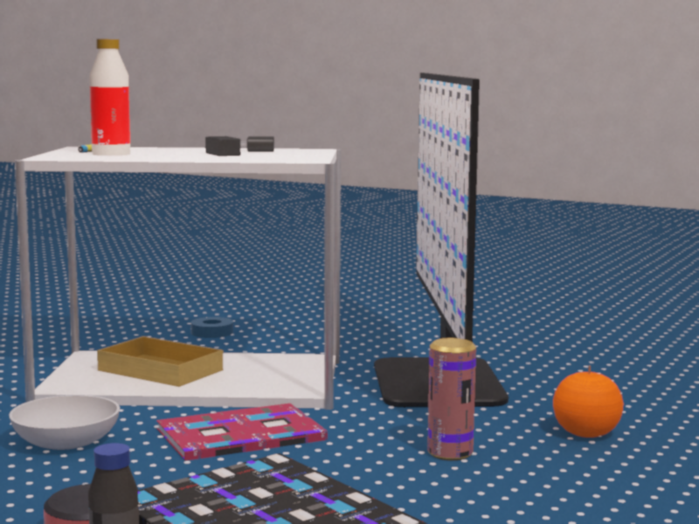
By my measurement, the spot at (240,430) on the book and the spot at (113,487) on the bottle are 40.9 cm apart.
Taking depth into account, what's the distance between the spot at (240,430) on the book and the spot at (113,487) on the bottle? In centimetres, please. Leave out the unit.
40.9
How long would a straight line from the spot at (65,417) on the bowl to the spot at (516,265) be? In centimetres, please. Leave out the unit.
134.6
